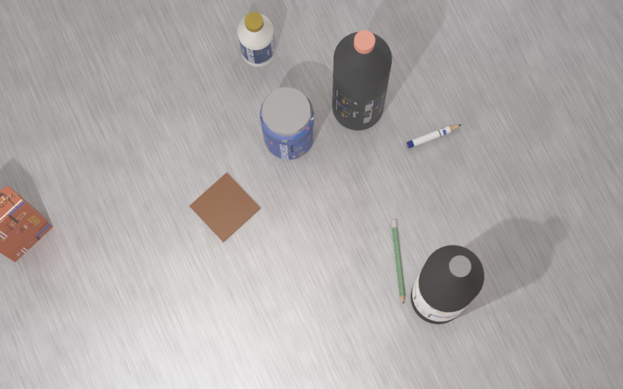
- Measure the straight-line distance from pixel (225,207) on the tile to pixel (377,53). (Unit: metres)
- From pixel (225,207) on the tile to pixel (377,53) it is 0.4 metres.
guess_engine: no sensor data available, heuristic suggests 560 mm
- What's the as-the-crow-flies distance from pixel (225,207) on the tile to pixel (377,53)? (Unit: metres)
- Measured in 3D, the distance from pixel (225,207) on the tile to pixel (377,53) is 0.4 metres.
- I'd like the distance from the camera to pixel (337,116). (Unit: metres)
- The camera sees pixel (337,116) at a depth of 1.89 metres.
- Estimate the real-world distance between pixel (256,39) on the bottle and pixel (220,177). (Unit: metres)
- The vector from pixel (256,39) on the bottle to pixel (220,177) has a length of 0.24 metres.
